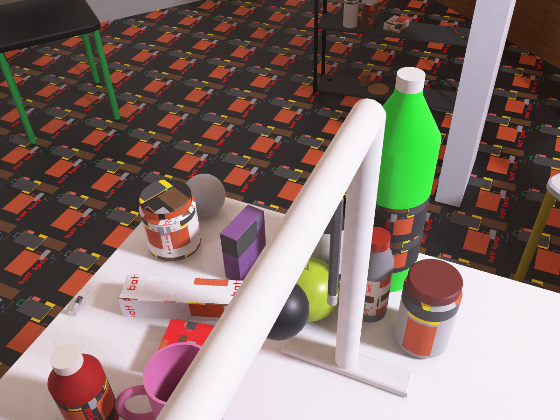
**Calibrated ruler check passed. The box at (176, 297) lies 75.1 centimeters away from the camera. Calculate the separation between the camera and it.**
75.1 centimeters.

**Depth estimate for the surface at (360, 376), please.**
68.8 centimeters.

